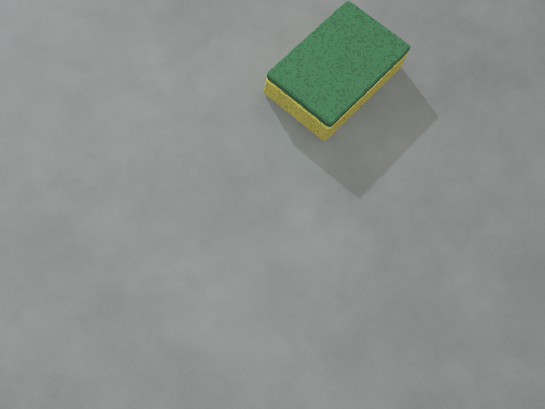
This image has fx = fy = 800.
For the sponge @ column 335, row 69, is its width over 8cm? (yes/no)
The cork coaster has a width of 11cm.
no
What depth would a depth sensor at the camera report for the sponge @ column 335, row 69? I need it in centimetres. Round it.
about 54cm
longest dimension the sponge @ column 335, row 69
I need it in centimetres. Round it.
about 9cm
